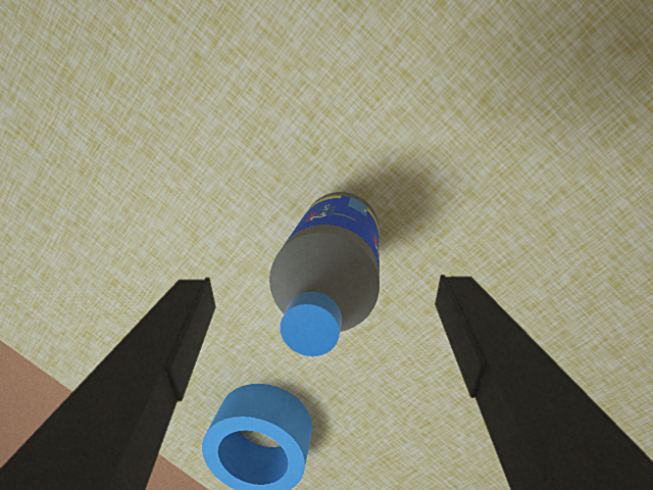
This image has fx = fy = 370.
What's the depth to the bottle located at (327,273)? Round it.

0.2 meters

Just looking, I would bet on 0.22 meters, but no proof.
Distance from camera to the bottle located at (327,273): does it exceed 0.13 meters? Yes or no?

Yes

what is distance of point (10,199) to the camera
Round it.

0.38 meters

